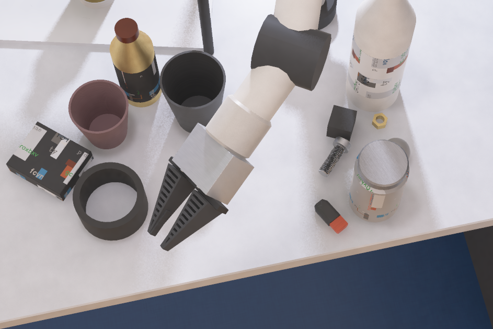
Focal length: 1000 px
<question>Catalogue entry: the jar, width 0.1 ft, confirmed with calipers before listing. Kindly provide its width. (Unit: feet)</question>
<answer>0.1</answer>
